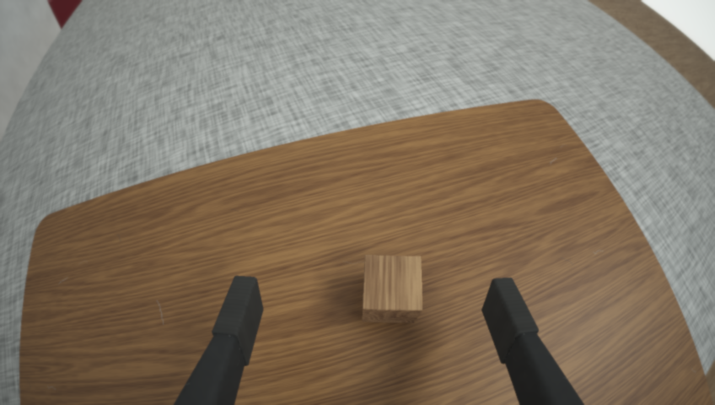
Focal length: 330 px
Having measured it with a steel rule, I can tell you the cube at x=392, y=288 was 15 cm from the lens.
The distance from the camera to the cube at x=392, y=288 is 15 cm.
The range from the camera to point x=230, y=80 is 28.6 cm.
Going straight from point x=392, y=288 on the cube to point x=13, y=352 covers 29.1 cm.
